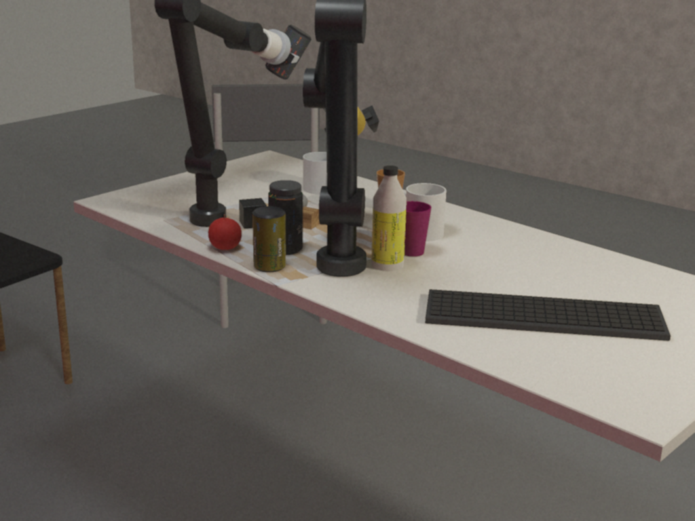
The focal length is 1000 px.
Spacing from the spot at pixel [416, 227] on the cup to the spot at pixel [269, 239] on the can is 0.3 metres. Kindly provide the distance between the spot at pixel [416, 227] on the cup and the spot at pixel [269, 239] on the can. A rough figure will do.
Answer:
0.3 metres
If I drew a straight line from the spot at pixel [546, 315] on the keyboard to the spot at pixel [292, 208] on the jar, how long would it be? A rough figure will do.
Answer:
About 0.5 metres
